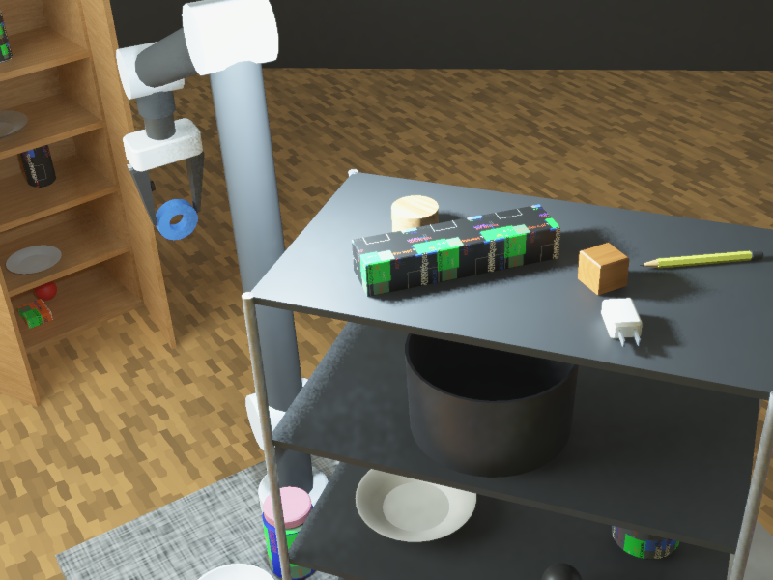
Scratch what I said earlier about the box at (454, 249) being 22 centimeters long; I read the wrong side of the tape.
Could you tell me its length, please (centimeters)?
Approximately 19.6 centimetres.
